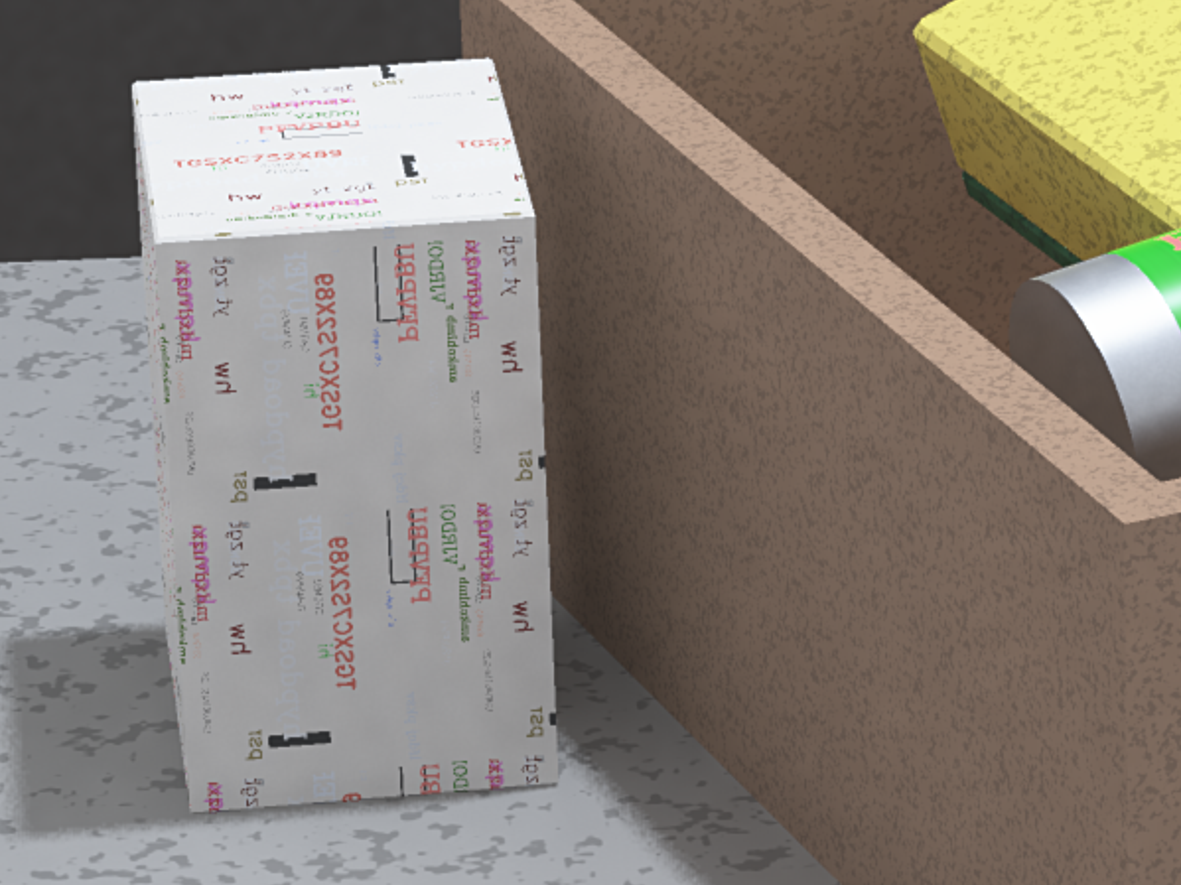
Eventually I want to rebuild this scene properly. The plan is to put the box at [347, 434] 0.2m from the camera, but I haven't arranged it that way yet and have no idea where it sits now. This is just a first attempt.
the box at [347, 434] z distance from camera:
1.4m.
